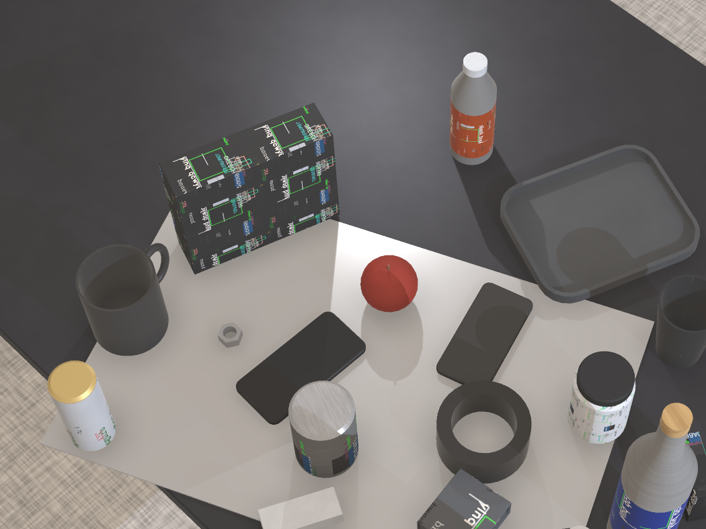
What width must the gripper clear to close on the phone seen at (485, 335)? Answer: ~0.07 m
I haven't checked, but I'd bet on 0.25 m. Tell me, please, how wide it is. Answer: ~0.07 m
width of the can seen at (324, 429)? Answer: ~0.07 m
